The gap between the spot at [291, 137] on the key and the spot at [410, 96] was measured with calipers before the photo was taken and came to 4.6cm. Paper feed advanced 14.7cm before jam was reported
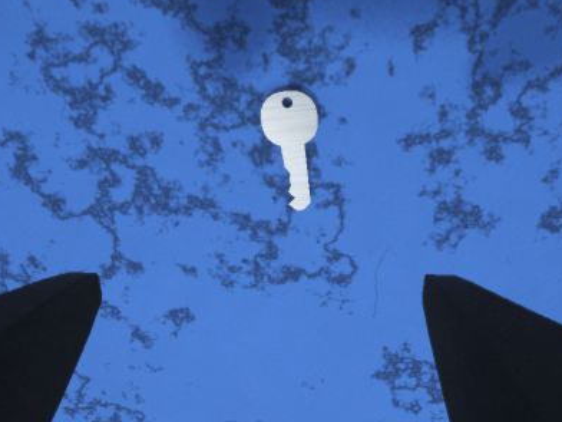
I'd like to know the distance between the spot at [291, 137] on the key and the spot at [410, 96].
4.6cm
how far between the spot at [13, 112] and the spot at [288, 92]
~10.6cm
